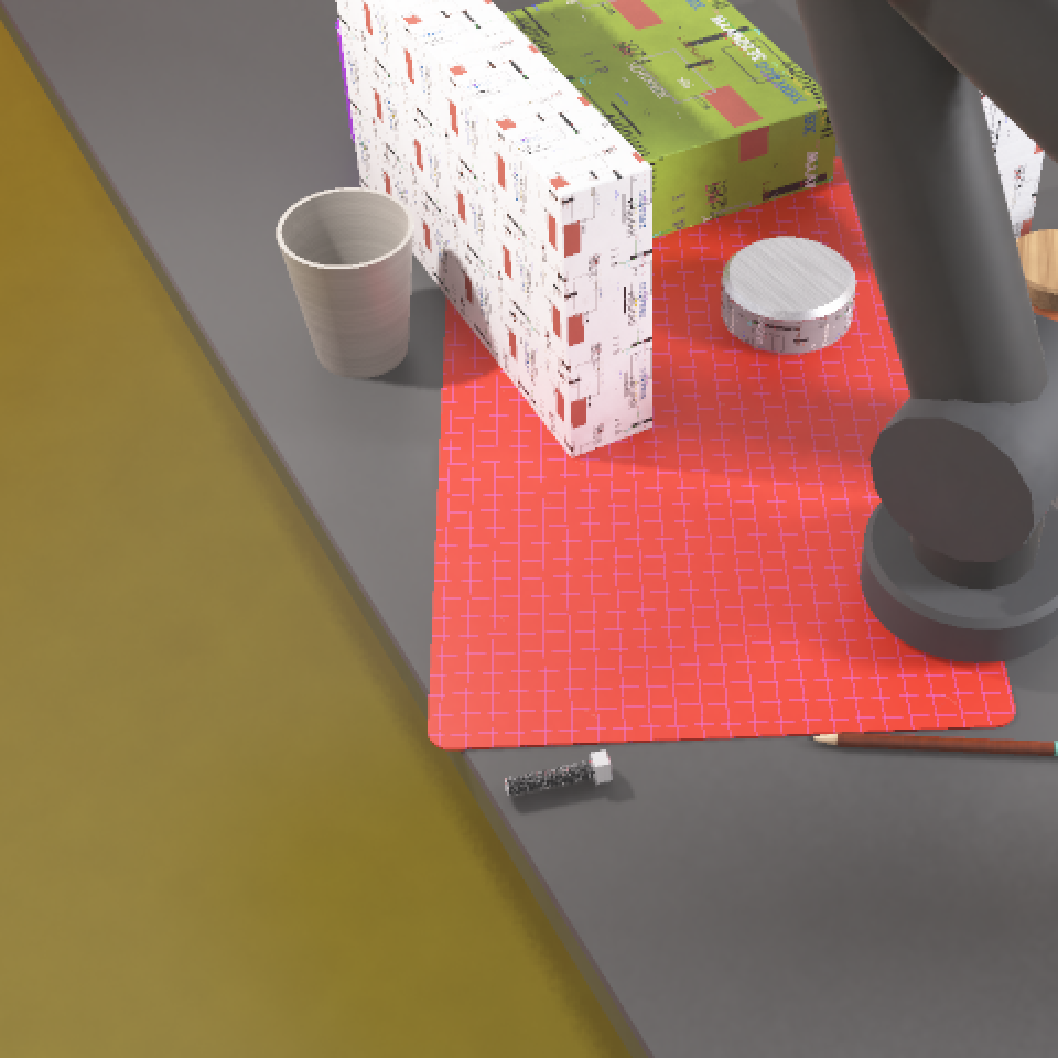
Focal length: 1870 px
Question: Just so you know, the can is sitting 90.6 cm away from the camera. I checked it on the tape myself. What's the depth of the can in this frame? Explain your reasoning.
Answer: Depth = 90.6 cm (as stated)
No estimate is needed, so the answer is 90.6 cm.
